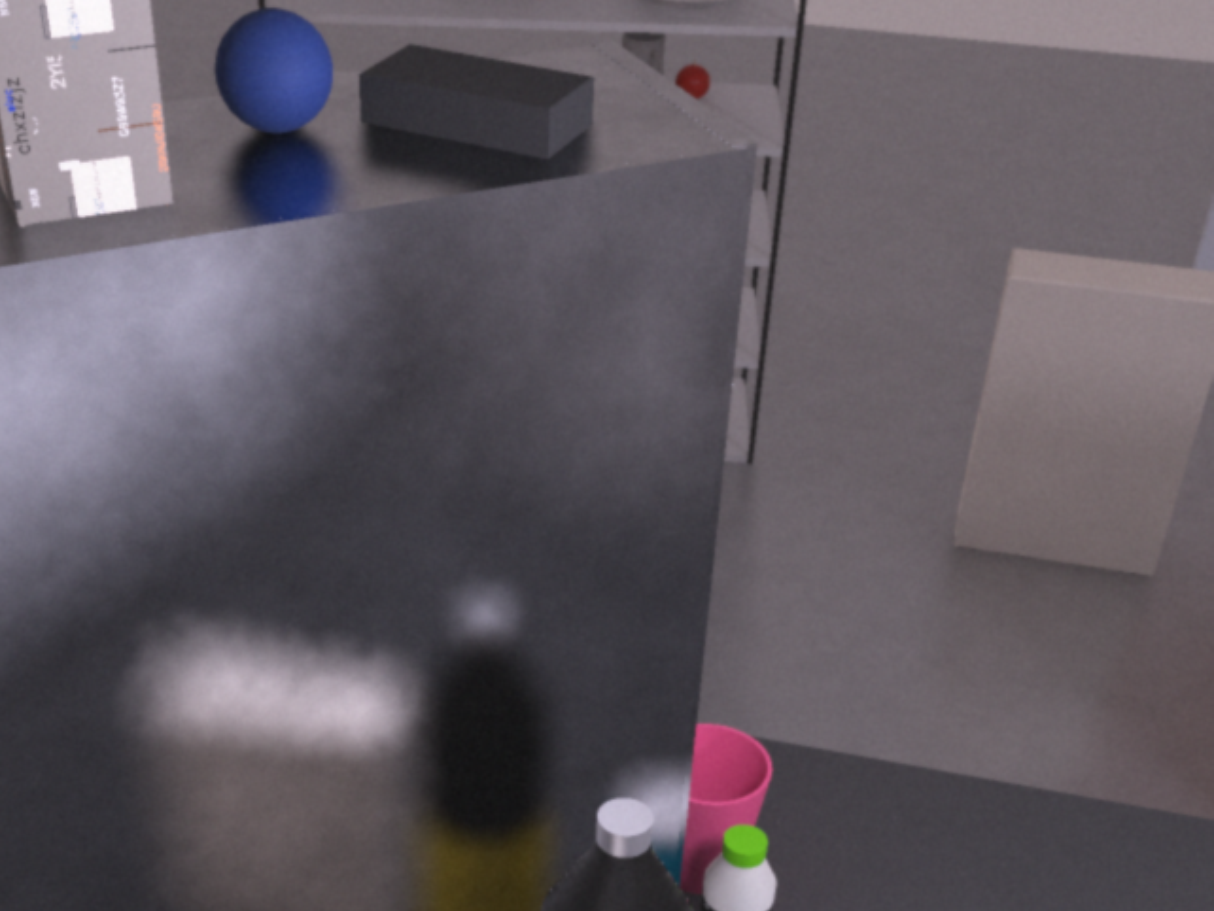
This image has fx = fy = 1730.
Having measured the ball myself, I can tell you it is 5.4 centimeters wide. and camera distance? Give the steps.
Physical size ≈ 5.4 cm, as given
Edge pixels: (216, 69), (331, 69)
Size in pixels = 331 - 216 = 115 px
Depth = focal length × physical size / size in pixels = 1730 × 5.4 / 115 = 81.2 cm
